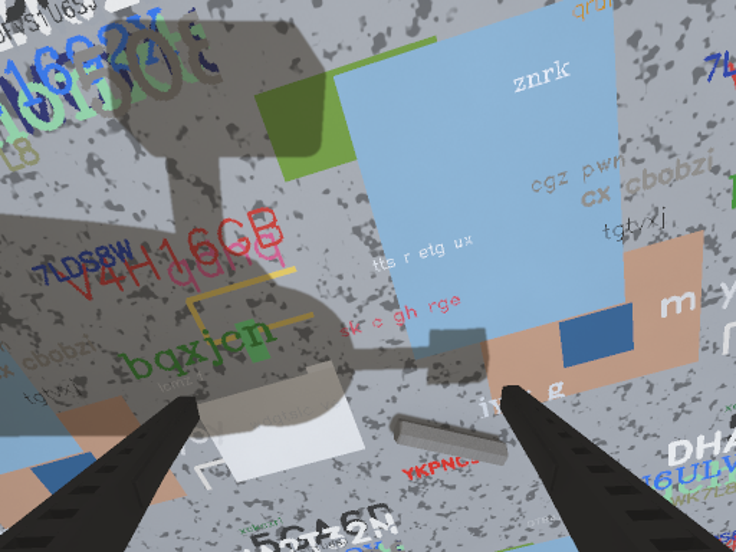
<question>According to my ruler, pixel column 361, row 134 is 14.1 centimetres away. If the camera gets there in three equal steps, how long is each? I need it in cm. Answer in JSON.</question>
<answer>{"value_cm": 4.7}</answer>
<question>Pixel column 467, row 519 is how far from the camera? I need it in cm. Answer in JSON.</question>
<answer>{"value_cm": 21.9}</answer>
